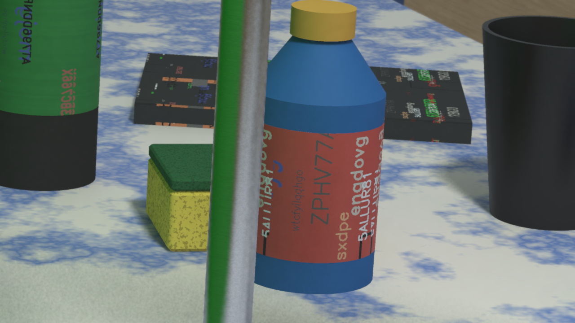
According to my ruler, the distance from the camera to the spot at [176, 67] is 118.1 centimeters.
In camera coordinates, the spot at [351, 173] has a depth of 87.7 centimeters.
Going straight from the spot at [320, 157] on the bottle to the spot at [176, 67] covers 31.9 centimeters.
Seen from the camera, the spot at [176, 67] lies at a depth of 118.1 centimeters.
